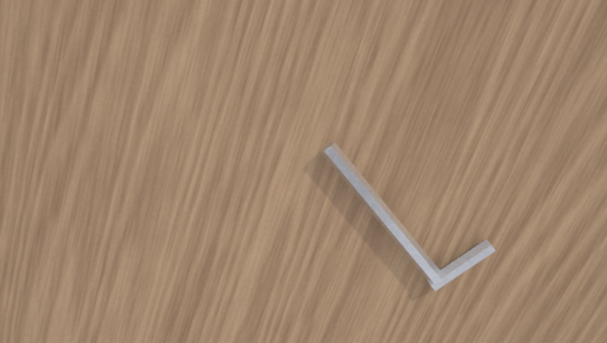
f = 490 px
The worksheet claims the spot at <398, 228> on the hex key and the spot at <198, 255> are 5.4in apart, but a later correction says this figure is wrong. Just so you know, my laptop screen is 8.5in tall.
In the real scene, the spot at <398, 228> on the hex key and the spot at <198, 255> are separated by 2.9in, point to point.
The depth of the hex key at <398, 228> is 6.7in.
